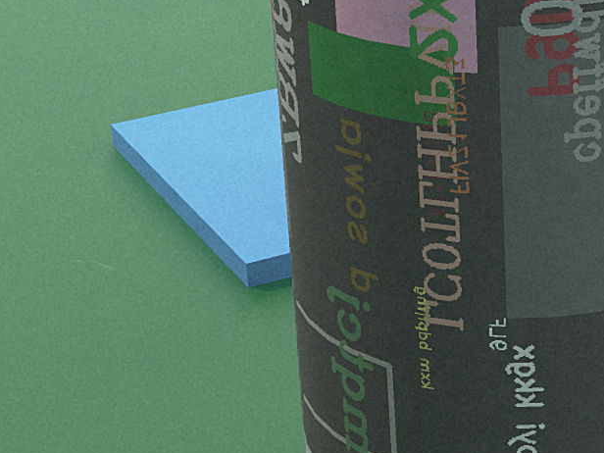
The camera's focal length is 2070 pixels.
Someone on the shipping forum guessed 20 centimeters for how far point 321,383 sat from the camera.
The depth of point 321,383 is 27.7 centimeters.
